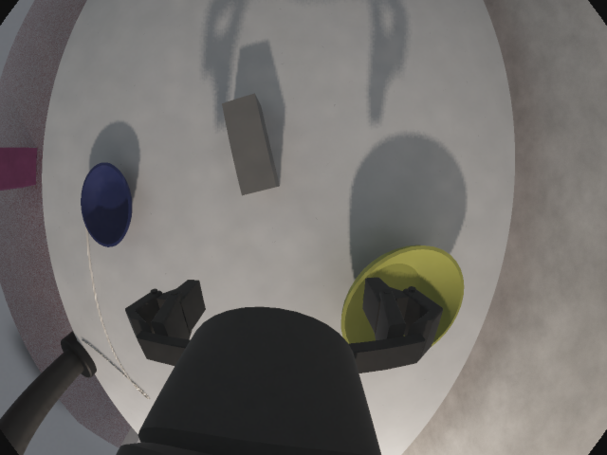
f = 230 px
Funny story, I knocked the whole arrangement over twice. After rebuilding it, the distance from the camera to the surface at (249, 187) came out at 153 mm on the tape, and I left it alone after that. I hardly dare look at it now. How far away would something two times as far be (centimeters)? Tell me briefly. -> It works out to 30.6 cm.
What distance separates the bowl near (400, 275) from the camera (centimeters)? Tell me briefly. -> The depth of the bowl near (400, 275) is 19.6 cm.
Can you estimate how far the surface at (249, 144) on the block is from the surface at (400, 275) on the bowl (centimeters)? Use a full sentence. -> Measured point to point, the surface at (400, 275) on the bowl and the surface at (249, 144) on the block are 17.1 cm apart.
